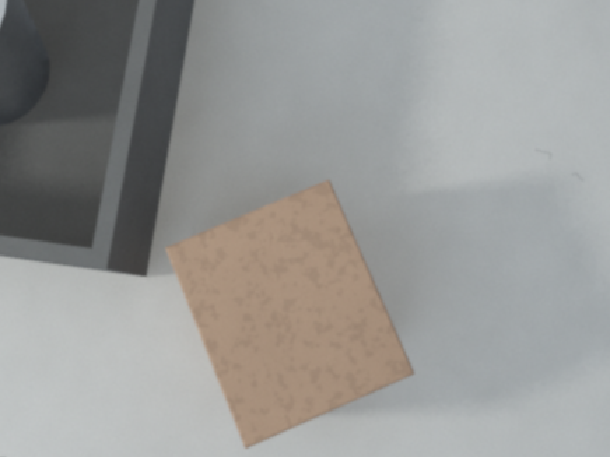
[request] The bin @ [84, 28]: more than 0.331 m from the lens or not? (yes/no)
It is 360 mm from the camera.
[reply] yes
